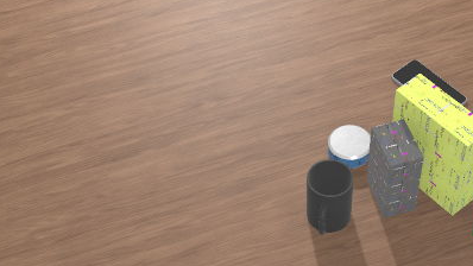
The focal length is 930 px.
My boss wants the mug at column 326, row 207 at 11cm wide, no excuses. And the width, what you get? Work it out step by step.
Depth ~ 163.3 cm
Edge pixels: (307, 197), (352, 197)
Apparent span = 352 - 307 = 45 px
Actual span = depth * apparent span / focal length = 163.3 * 45 / 930 = 7.9 cm
